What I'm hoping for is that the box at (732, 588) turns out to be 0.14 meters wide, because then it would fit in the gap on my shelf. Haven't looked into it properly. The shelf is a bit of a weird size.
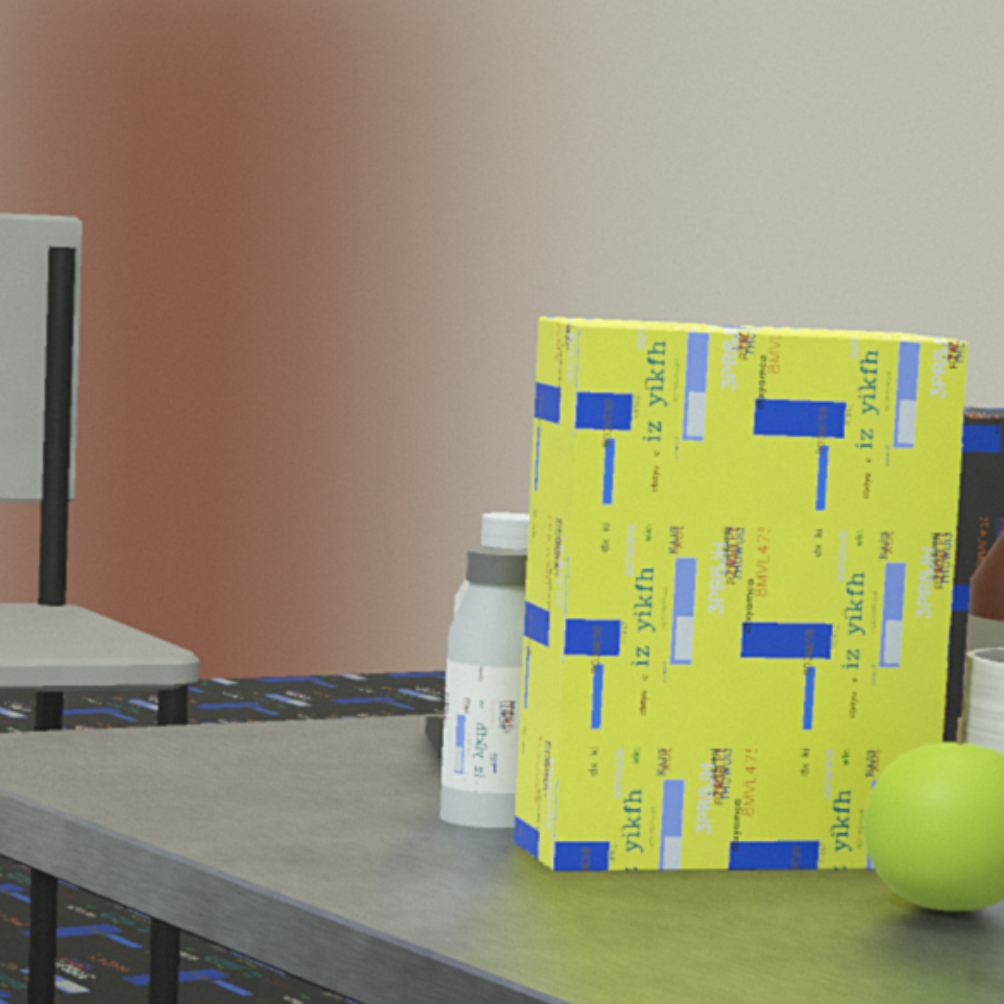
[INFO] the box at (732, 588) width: 0.17 meters
